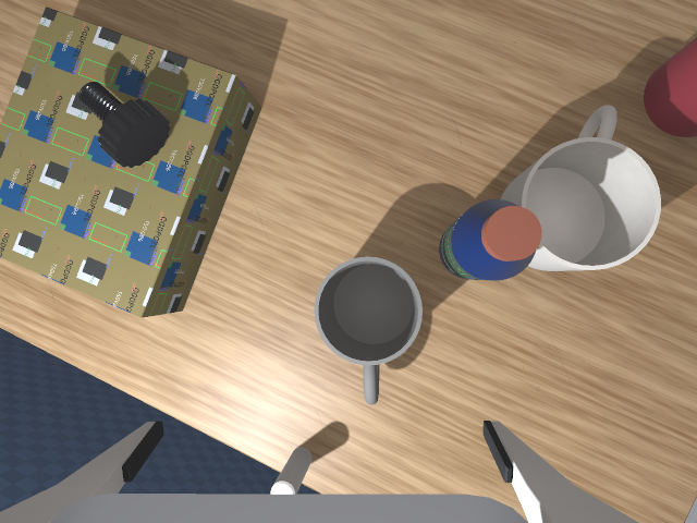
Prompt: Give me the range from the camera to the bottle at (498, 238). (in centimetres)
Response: 25.9 centimetres from the camera.

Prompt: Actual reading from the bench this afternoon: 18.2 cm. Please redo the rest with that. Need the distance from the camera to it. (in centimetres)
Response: That's 18.2 centimetres.

